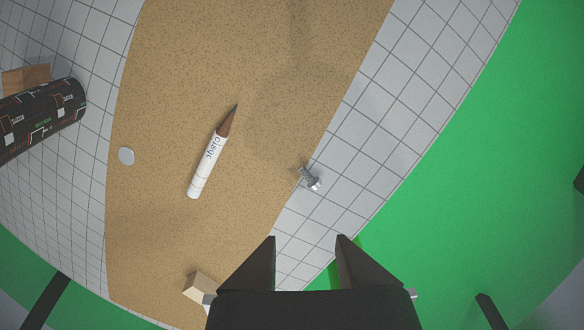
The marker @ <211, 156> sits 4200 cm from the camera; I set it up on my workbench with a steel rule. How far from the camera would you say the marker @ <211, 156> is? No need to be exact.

I think there's been a mix-up: it looks like 24 cm, not 4200 cm.

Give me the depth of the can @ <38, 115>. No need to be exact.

About 15 cm.

